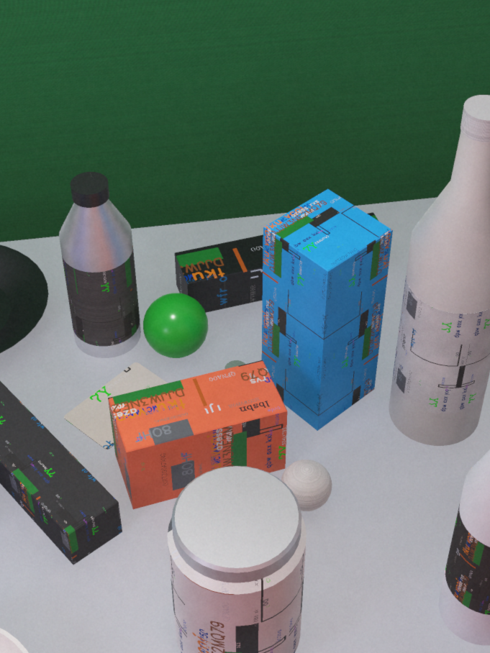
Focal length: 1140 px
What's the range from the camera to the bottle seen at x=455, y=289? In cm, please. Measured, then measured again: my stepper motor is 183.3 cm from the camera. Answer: About 80.8 cm.
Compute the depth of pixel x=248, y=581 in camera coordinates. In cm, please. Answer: About 68.9 cm.
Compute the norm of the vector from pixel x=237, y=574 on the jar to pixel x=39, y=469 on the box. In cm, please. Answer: About 23.8 cm.
